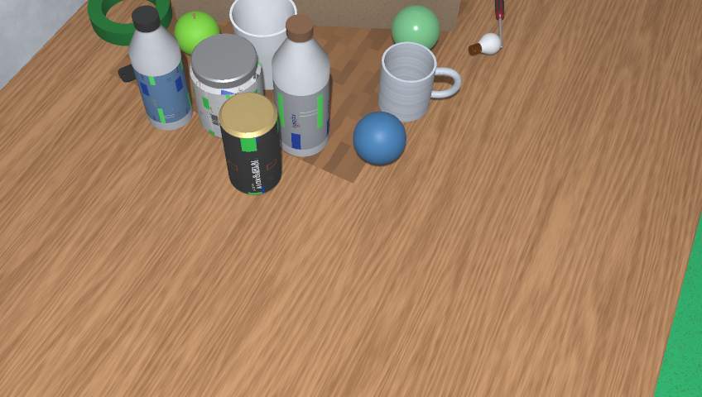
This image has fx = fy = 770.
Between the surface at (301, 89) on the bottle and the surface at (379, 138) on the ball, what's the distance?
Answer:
They're about 0.116 meters apart.
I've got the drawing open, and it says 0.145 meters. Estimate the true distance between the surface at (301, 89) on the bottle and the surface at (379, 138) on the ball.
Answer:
No need to estimate: it's 0.145 meters.
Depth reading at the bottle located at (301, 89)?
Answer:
1.084 meters.
